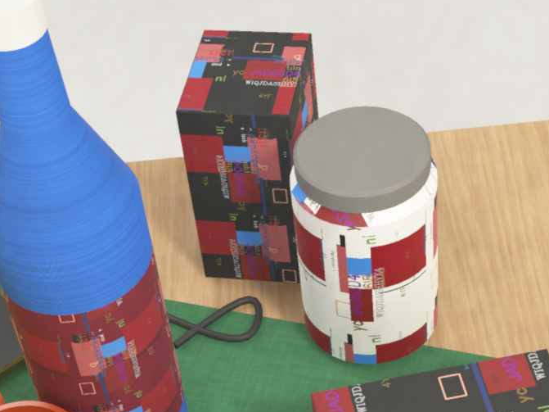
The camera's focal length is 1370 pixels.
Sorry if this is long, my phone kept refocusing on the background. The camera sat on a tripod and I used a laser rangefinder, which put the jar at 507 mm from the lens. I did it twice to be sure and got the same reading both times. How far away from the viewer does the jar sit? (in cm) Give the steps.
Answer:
Distance ≈ 50.7 cm (from the question)
Answer: 50.7 cm
